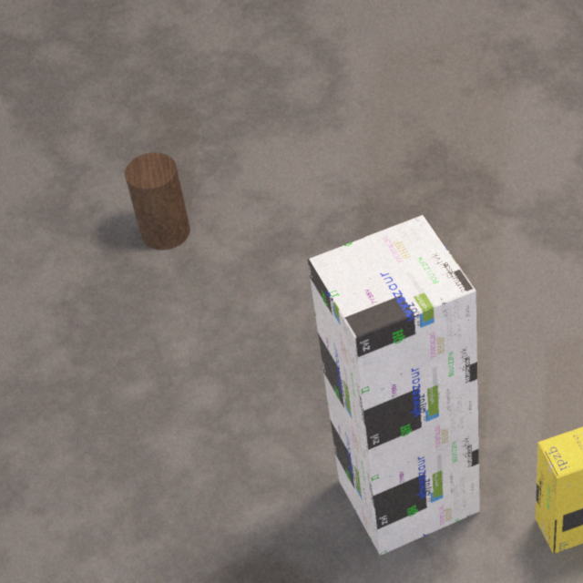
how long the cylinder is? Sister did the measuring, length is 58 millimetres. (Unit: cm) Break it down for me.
Actual size ≈ 5.8 cm, as given
There's nothing to calculate: the length is 5.8 cm.
